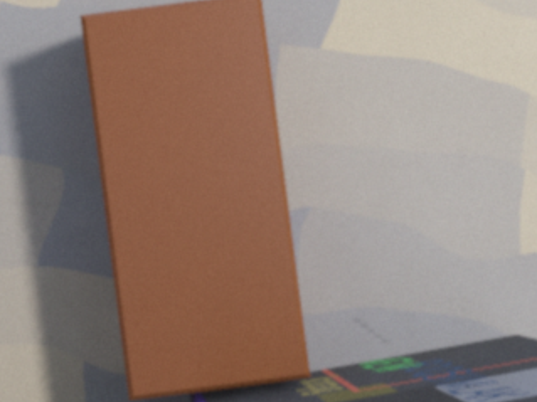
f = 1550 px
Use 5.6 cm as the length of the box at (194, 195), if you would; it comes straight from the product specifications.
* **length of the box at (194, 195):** 5.6 cm
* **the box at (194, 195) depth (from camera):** 22.5 cm
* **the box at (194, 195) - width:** 2.6 cm
